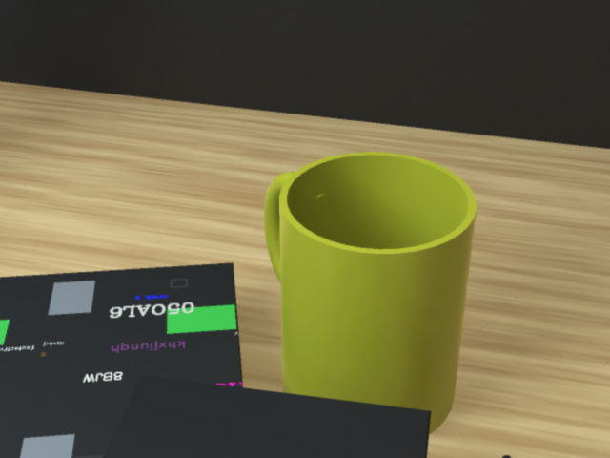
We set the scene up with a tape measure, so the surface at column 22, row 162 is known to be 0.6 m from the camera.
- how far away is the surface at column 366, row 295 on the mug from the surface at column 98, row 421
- 0.117 m
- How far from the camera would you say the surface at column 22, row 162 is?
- 0.6 m
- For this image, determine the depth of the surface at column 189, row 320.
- 0.42 m
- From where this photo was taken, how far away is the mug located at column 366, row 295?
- 0.348 m
